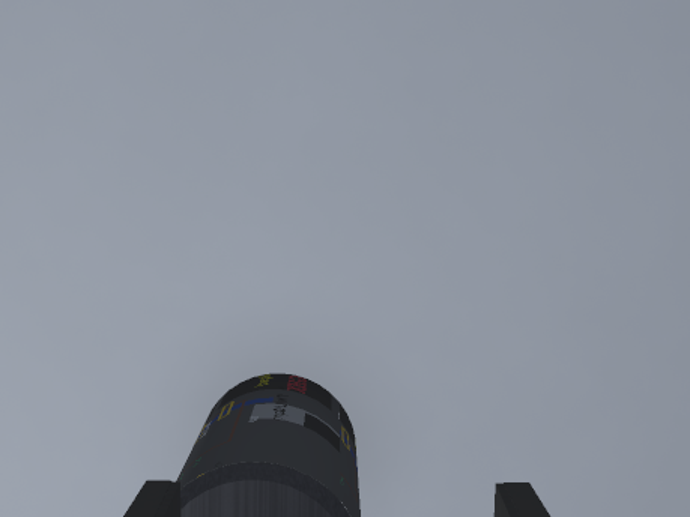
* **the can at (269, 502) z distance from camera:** 0.24 m
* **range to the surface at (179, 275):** 0.34 m
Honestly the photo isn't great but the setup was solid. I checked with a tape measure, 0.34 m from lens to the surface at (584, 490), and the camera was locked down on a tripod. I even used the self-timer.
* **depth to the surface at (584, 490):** 0.34 m
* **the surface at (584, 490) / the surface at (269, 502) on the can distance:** 0.18 m
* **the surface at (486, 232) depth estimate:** 0.32 m
